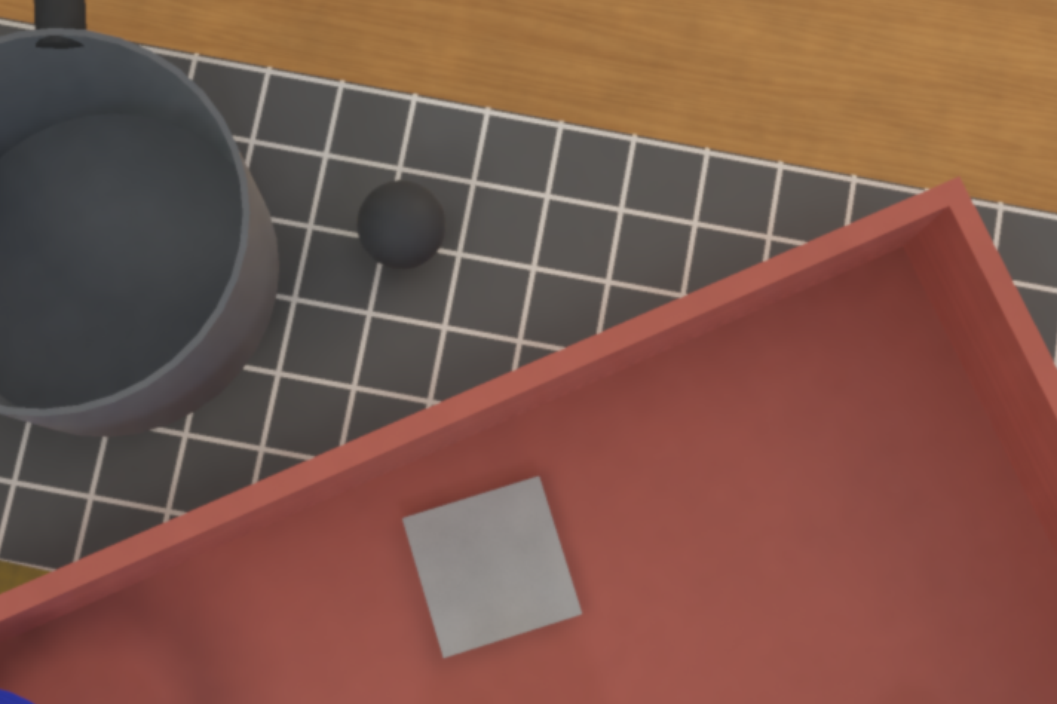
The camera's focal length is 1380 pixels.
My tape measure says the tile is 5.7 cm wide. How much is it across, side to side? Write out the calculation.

Real size = 5.7 cm (as stated)
No estimate is needed, so the answer is 5.7 cm.
